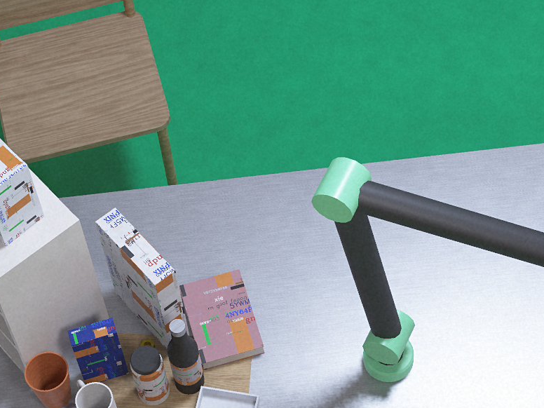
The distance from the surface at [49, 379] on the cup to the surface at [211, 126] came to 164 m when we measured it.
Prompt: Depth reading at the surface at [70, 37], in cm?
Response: Around 417 centimeters.

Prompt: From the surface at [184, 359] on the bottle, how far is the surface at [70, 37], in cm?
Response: Around 152 centimeters.

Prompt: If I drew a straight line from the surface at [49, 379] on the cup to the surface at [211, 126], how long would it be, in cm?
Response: It looks closer to 164 centimeters, so I'd double-check that 164 m.

